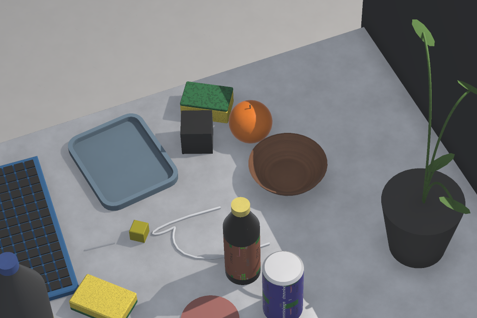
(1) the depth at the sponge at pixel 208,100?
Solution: Roughly 2.37 m
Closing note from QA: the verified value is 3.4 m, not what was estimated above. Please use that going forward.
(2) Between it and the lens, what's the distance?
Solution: 3.4 m
